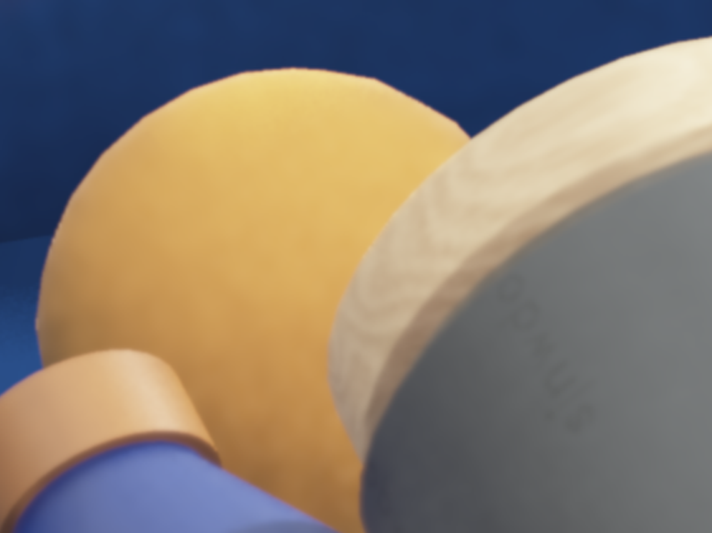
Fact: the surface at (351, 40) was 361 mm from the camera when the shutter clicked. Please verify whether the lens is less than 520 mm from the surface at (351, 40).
yes
